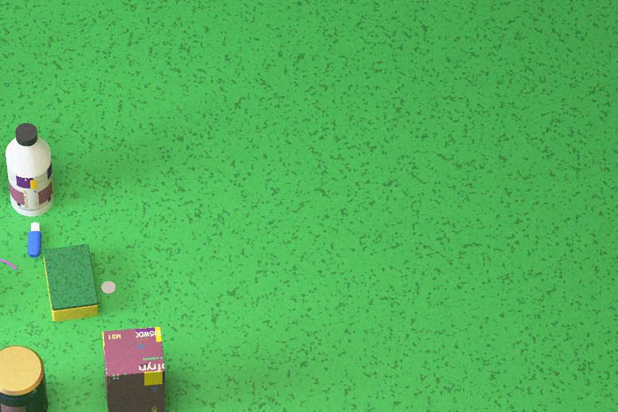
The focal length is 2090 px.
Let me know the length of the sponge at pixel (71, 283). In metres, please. It's 0.1 m long.
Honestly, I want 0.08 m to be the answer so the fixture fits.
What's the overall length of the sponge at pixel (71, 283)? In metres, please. 0.1 m.
